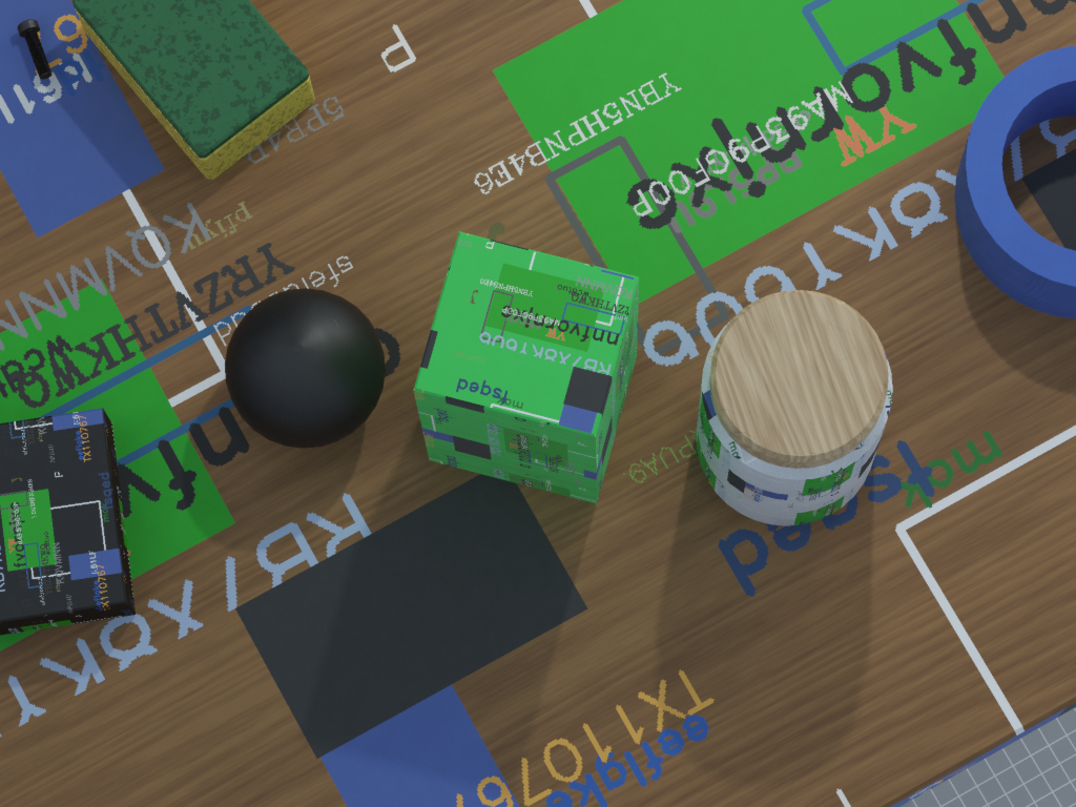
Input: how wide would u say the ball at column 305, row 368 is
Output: 0.07m
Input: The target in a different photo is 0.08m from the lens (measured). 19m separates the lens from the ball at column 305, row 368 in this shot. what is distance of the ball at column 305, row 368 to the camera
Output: I think there's been a mix-up: it looks like 1.4m, not 19m.
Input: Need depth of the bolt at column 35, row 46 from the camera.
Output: 1.5m
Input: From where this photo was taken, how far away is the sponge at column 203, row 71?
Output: 1.46m
